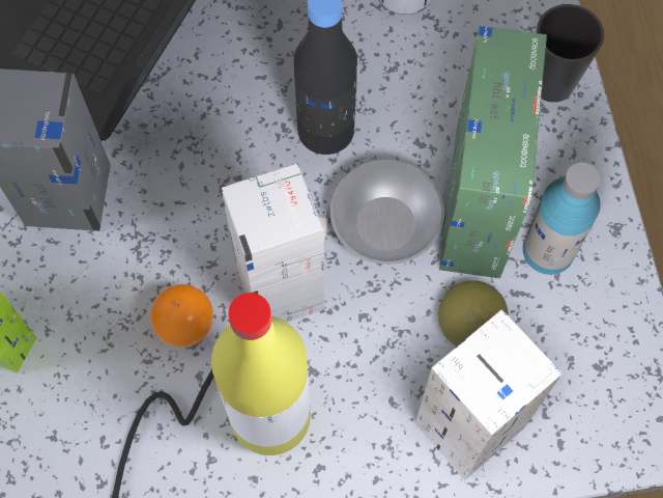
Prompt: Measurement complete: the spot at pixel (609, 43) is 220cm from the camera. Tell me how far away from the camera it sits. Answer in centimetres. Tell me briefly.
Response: Seen from the camera, the spot at pixel (609, 43) lies at a depth of 220cm.

